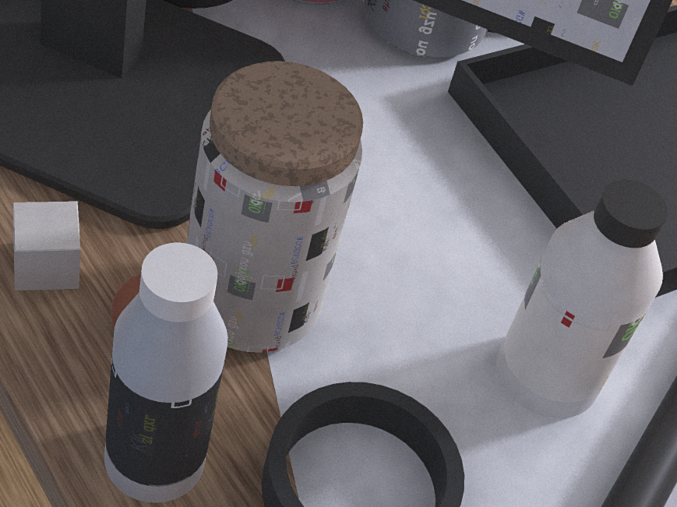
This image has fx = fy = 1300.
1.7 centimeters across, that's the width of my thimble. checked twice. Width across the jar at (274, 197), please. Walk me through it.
Depth: about 60.6 cm
Endpoints: (193, 191), (344, 222)
Size in pixels = sqrt((344 - 193)^2 + (222 - 191)^2) = 154 px
Physical size = depth * size in pixels / focal length = 60.6 * 154 / 1300 = 7.2 cm
